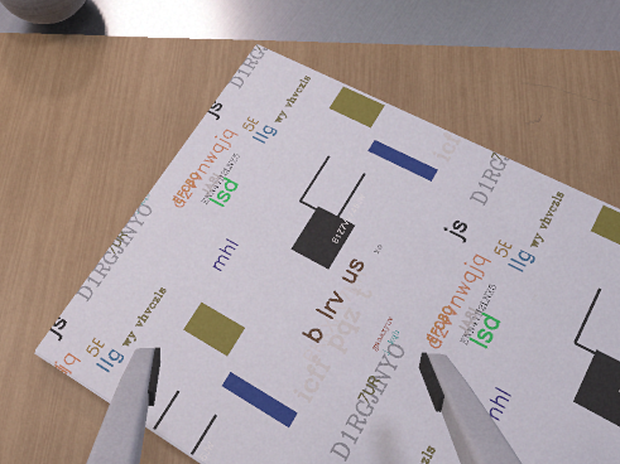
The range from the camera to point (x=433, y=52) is 32.4 centimetres.
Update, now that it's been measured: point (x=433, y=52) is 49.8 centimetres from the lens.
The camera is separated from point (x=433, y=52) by 49.8 centimetres.
